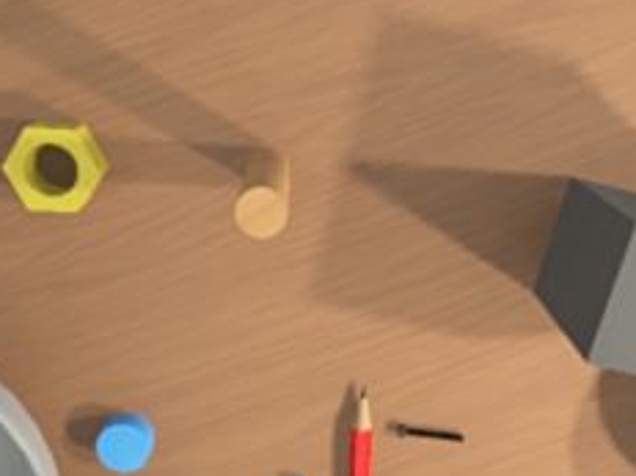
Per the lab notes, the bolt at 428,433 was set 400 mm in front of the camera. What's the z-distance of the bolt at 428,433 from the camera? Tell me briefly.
Seen from the camera, the bolt at 428,433 lies at a depth of 400 mm.
